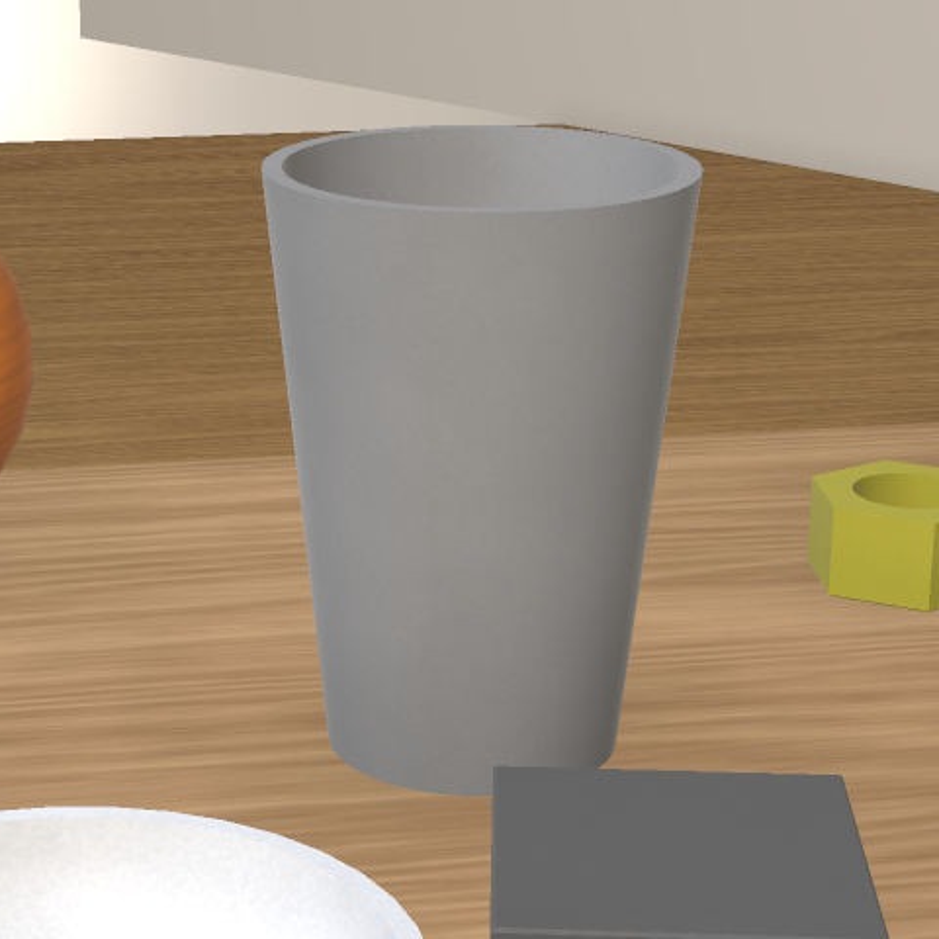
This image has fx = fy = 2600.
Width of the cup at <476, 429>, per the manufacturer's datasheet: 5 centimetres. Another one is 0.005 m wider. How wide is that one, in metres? That would be 0.055 m.
